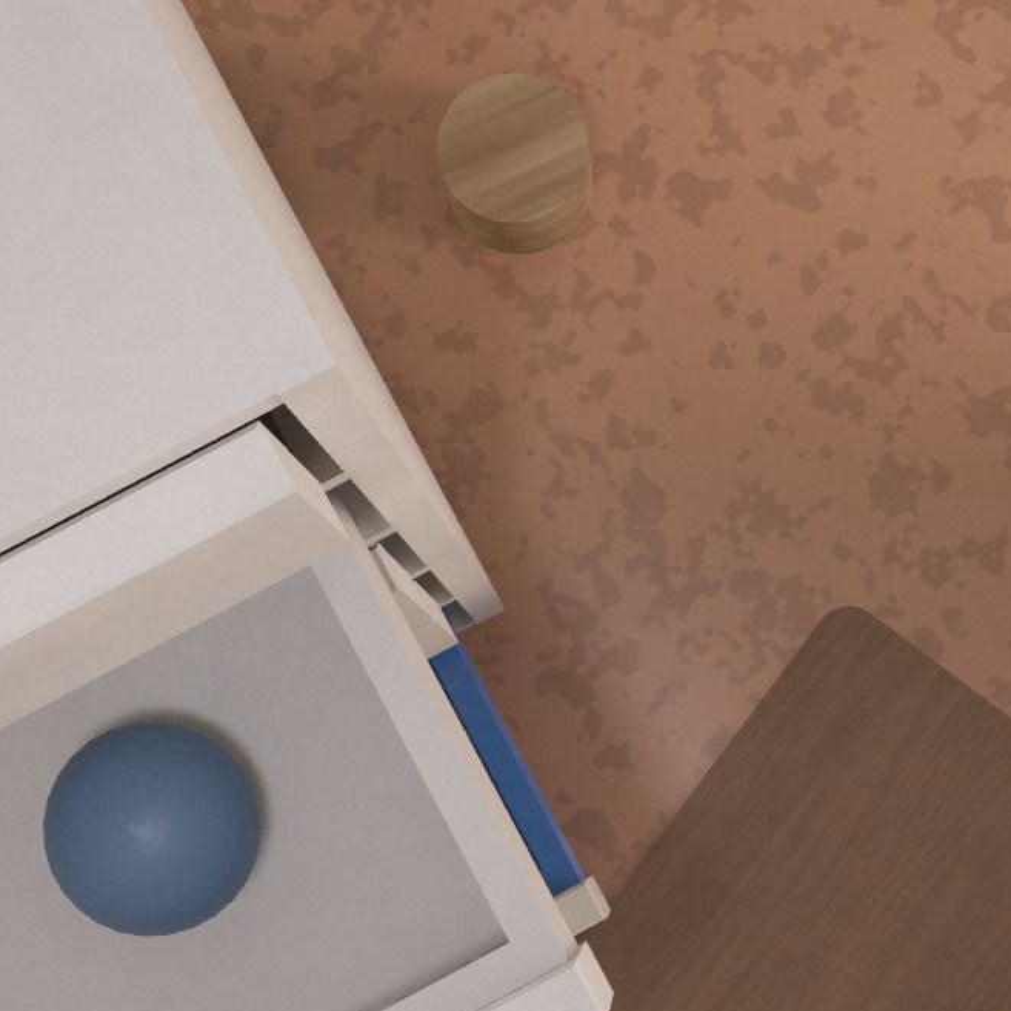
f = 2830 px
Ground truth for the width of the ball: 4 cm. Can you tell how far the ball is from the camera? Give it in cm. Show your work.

True span = 4.0 cm (as stated)
Opposite edges: (75, 905), (228, 752)
Span in pixels = sqrt((228 - 75)^2 + (905 - 752)^2) = 216 px
Distance = focal length * true span / span in pixels = 2830 * 4.0 / 216 = 52.4 cm
